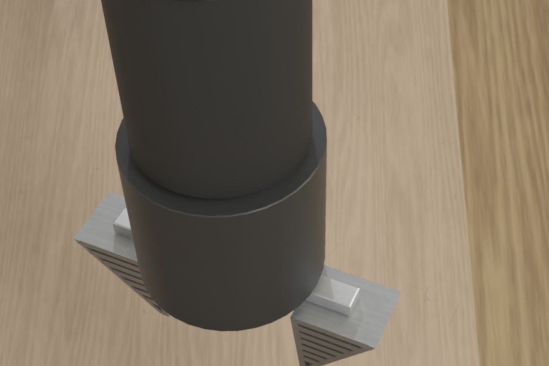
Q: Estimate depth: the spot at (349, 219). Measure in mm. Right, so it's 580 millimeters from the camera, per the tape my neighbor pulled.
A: 580mm
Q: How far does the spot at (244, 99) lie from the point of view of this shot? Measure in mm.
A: 261mm
